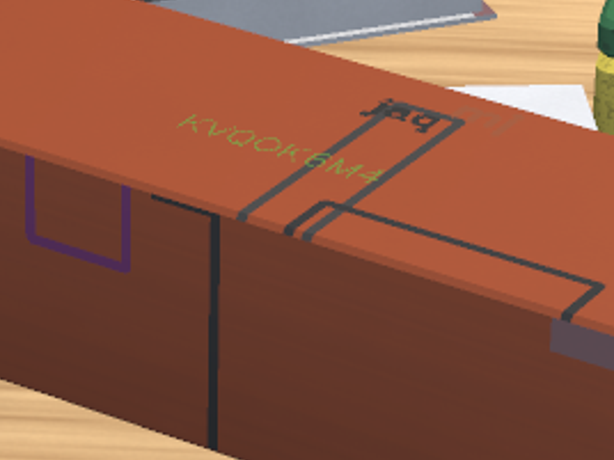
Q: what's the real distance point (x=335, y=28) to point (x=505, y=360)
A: Roughly 15.7 cm in a straight line.
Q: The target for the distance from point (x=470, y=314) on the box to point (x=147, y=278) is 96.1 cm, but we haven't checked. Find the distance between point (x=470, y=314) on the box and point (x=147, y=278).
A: About 4.9 cm, straight-line.
